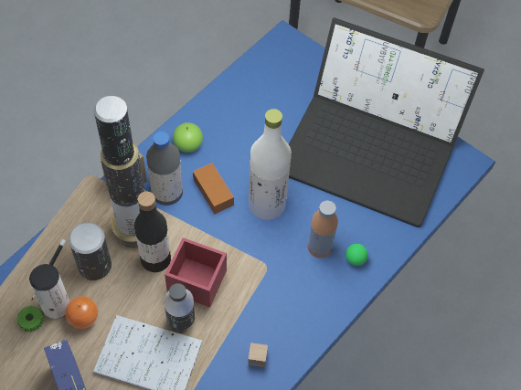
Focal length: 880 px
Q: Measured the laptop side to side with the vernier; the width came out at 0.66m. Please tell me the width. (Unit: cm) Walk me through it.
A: Real span = 66.0 cm (as stated)
No estimate is needed, so the answer is 66.0 cm.
